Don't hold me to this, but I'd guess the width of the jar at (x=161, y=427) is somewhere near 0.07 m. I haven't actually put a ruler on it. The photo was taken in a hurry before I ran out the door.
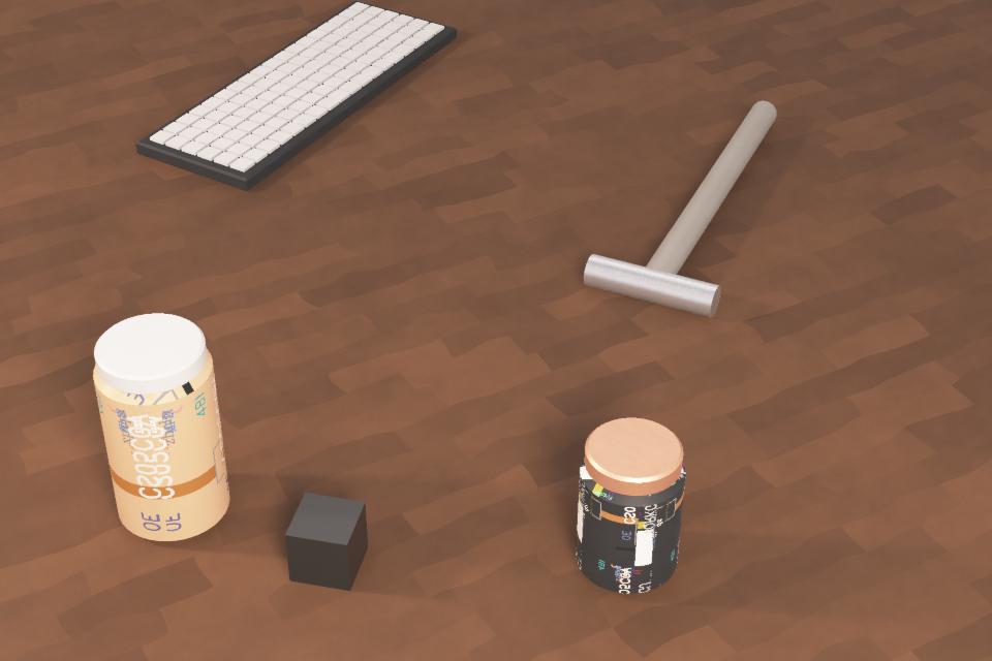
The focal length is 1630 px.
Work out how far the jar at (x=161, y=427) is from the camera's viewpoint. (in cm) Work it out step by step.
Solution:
Actual span: about 7.5 cm
Edge pixels: (104, 438), (219, 416)
Span in the image = sqrt((219 - 104)^2 + (438 - 416)^2) = 117 px
Distance from the camera = focal length * actual span / span in the image = 1630 * 7.5 / 117 = 104.5 cm
